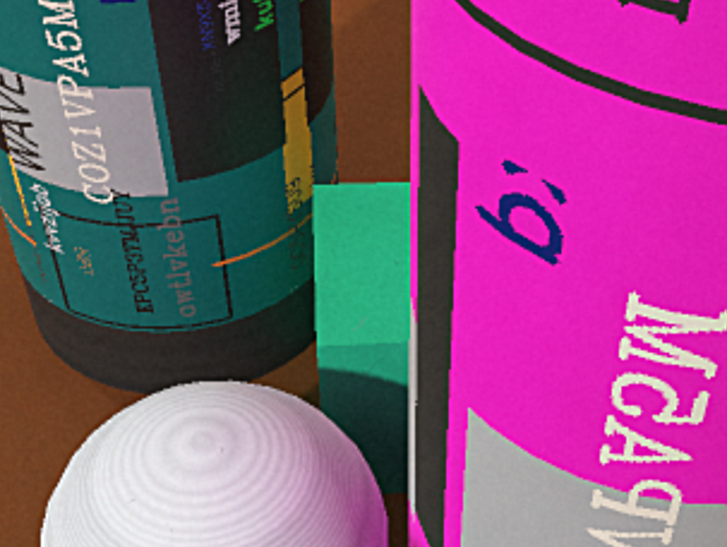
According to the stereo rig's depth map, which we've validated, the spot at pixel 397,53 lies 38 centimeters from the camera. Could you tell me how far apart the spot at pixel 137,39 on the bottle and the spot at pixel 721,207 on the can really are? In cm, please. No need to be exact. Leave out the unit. 14
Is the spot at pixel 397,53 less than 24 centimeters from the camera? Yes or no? No.
